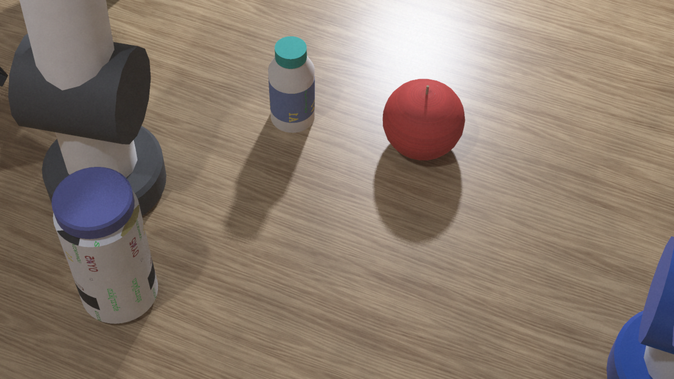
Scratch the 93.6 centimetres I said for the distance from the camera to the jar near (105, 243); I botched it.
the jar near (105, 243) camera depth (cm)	77.6
